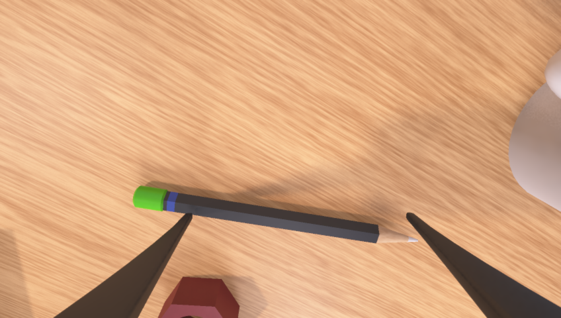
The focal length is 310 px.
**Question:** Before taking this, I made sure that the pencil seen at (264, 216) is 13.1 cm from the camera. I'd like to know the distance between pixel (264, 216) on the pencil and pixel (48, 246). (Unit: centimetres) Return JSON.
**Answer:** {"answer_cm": 10.6}

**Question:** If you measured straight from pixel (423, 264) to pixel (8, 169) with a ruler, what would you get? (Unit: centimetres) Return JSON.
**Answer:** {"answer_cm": 19.5}

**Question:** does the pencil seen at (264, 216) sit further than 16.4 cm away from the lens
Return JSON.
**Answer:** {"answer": false}

